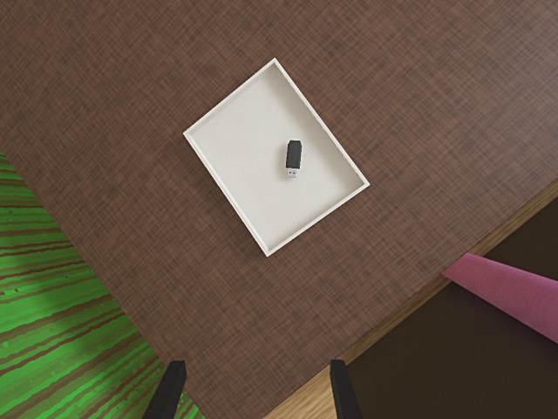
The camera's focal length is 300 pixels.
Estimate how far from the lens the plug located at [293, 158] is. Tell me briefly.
0.395 meters or so.
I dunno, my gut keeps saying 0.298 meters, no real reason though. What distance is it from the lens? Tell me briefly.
Estimated at 0.395 meters.
